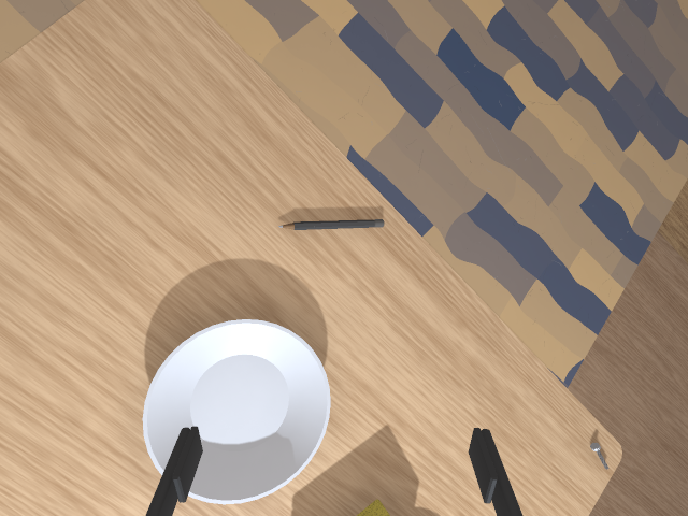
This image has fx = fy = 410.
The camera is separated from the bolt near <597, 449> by 45 centimeters.
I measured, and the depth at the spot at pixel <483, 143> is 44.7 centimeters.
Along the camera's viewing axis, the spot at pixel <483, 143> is 44.7 centimeters out.
